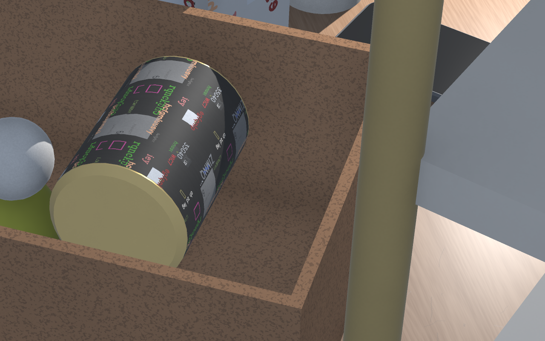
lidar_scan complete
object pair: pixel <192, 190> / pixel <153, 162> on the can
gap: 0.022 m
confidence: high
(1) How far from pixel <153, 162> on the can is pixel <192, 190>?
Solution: 0.022 m
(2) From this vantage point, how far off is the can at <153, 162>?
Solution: 0.676 m
